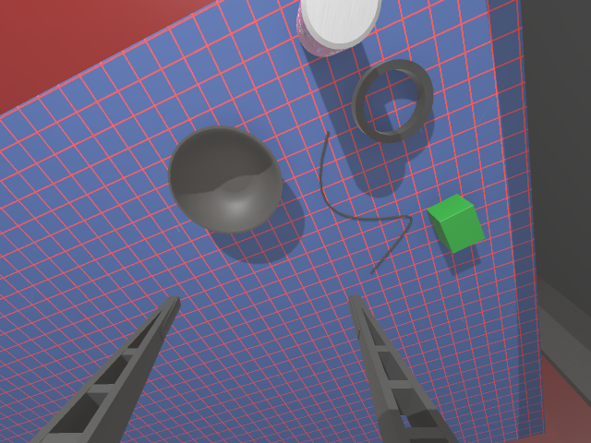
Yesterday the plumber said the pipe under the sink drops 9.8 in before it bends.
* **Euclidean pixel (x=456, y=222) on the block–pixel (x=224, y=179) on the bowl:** 13.2 in
